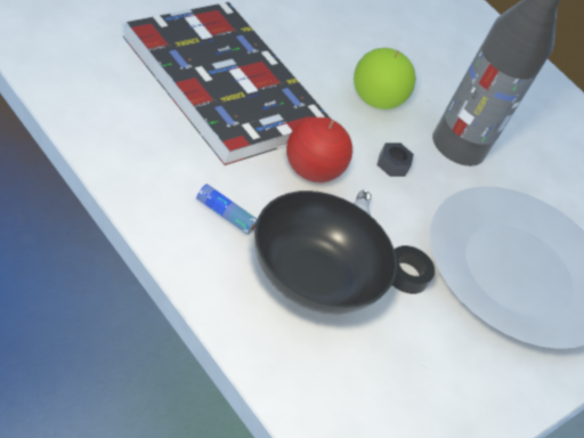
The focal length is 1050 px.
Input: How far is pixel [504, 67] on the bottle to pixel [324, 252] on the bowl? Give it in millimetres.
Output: Straight-line distance, pixel [504, 67] on the bottle to pixel [324, 252] on the bowl: 309 mm.
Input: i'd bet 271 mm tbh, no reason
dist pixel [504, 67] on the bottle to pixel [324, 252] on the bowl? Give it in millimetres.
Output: Taking depth into account, pixel [504, 67] on the bottle and pixel [324, 252] on the bowl are 309 mm apart.
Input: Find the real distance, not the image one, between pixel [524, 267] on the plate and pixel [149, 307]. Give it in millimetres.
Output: A string stretched from pixel [524, 267] on the plate to pixel [149, 307] would measure 1131 mm.
